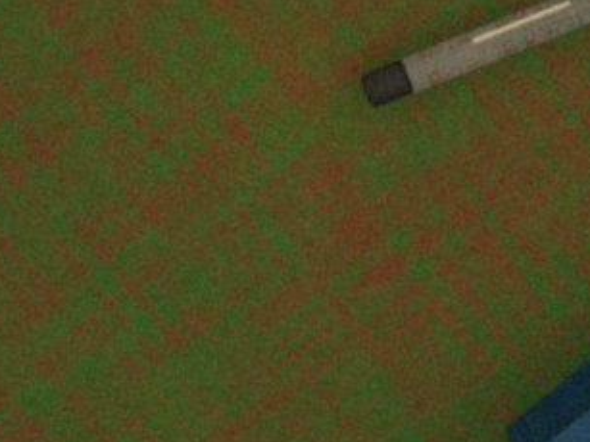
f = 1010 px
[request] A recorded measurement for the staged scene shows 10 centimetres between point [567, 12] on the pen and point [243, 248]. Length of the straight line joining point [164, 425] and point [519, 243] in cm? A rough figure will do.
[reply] Straight line: 11 centimetres.
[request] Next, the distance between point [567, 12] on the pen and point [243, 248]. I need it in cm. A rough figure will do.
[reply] It comes to 10 centimetres.
